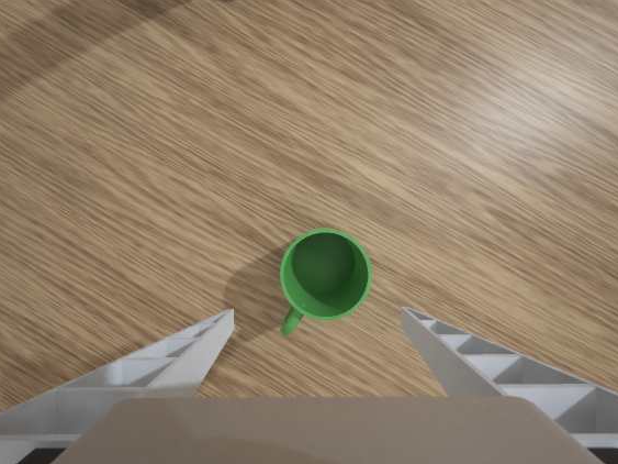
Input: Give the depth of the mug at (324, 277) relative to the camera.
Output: 12.5 inches
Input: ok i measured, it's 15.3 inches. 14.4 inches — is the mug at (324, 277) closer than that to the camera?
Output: No
